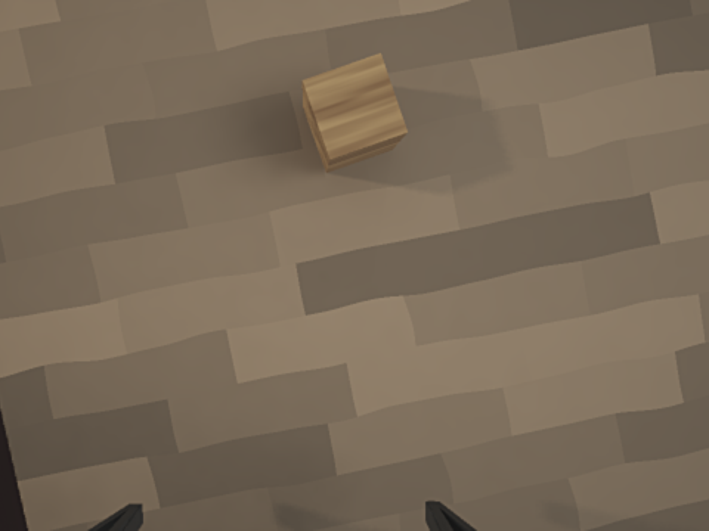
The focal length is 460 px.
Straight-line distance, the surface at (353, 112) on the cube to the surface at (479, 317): 0.1 m.
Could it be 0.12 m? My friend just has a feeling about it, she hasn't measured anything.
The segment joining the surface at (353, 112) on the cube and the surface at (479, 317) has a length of 0.1 m.
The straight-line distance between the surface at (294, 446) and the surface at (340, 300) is 0.06 m.
